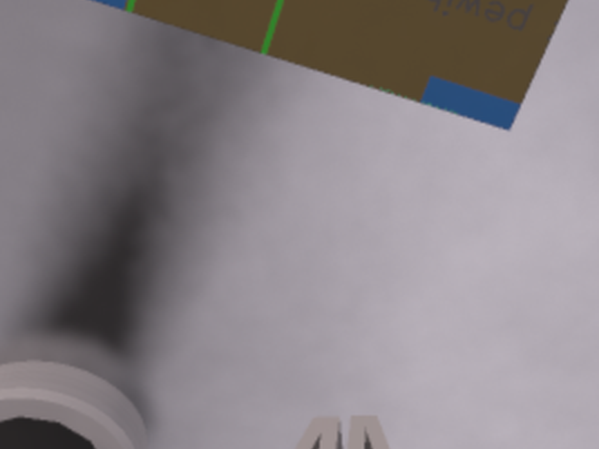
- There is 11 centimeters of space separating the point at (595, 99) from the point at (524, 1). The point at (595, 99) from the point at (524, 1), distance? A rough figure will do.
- 11 centimeters
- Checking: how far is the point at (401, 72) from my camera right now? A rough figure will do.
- about 31 centimeters
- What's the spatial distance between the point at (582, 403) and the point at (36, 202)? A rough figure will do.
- about 26 centimeters
